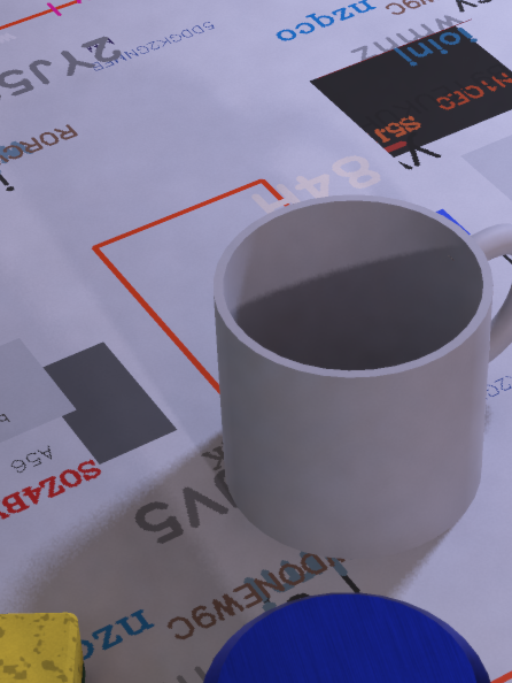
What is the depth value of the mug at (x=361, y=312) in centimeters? 67.7
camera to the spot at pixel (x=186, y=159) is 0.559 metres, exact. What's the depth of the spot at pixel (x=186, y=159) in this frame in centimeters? 55.9
